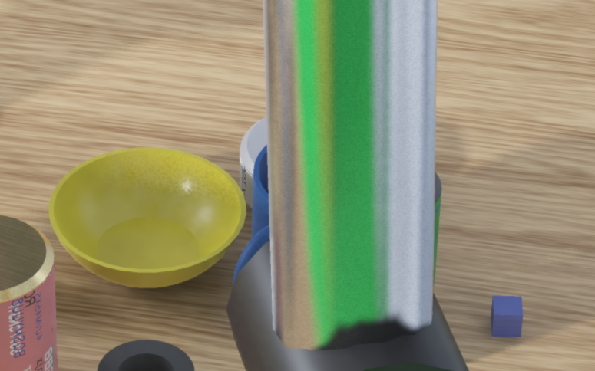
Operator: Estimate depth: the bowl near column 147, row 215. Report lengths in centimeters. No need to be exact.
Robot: 184
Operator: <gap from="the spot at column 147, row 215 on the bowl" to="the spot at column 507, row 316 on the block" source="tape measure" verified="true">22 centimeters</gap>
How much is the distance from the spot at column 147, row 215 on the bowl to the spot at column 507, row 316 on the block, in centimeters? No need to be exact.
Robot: 22
